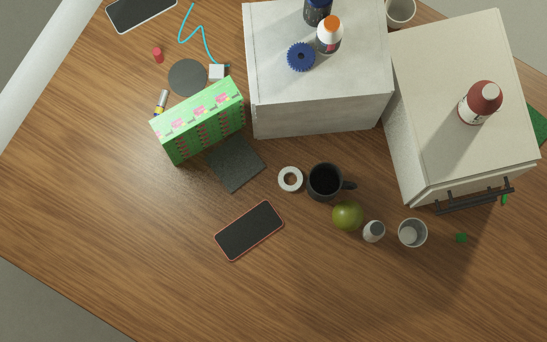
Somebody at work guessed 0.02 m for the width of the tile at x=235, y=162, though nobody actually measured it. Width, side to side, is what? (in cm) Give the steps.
Depth ~ 237.5 cm
Edges: (217, 176), (252, 149)
Size in the image = sqrt((252 - 217)**2 + (176 - 149)**2) = 44 px
Focal length ~ 1030 px
Physical size = depth * size in the image / focal length = 237.5 * 44 / 1030 = 10.1 cm
